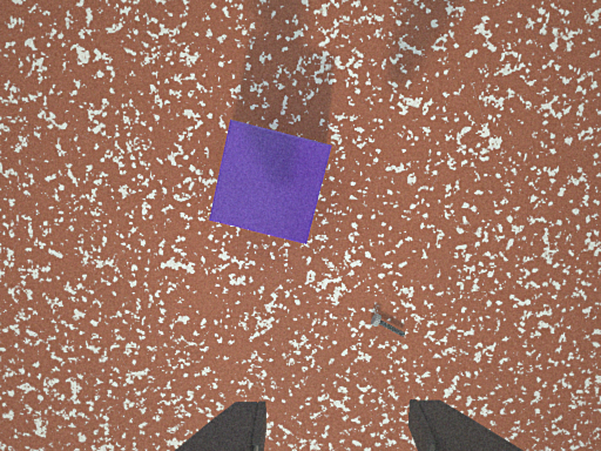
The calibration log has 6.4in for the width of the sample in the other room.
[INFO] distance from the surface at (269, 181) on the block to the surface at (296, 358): 4.6in
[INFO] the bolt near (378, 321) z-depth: 8.2in
